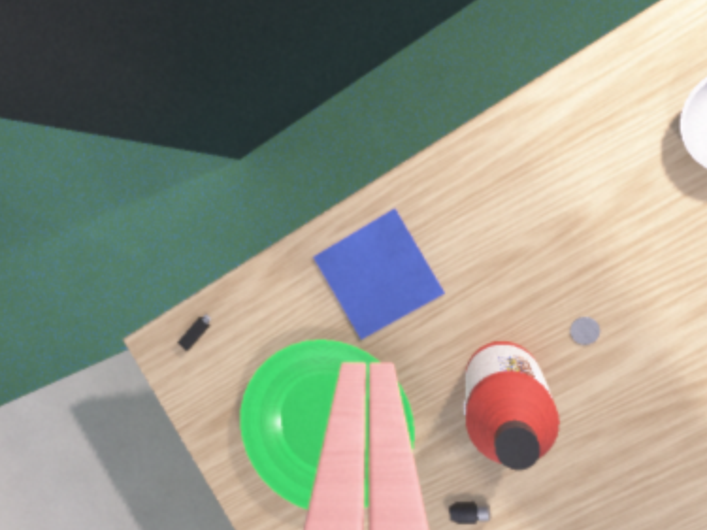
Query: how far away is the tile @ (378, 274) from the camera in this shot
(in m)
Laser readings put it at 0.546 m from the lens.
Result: 0.546 m
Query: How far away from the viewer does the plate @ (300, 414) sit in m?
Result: roughly 0.577 m
